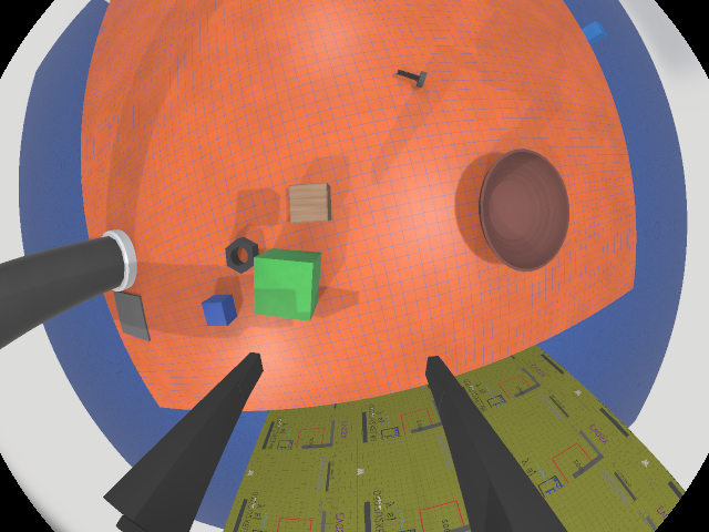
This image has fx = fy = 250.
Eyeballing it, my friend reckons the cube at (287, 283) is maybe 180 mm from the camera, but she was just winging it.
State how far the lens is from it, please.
206 mm
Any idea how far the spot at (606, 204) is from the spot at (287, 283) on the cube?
456 mm
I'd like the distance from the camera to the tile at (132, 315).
270 mm
